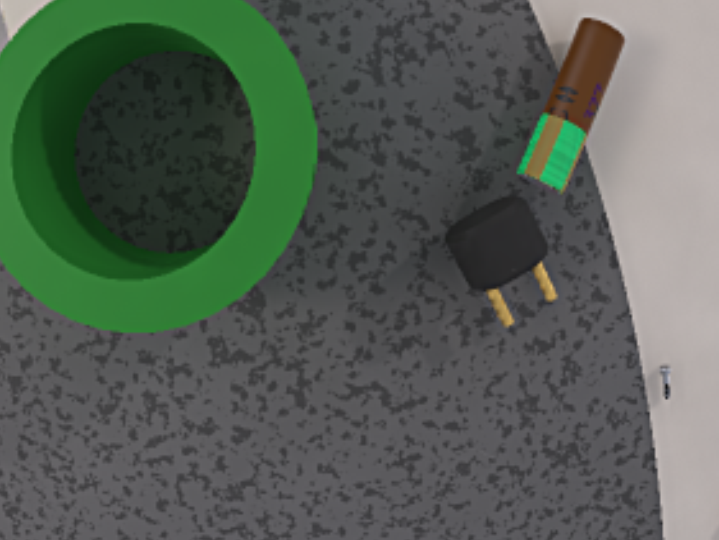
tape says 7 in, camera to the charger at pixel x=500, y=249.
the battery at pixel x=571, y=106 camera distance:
7 in
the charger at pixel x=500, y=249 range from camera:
7 in
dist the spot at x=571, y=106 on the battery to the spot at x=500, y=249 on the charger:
2 in
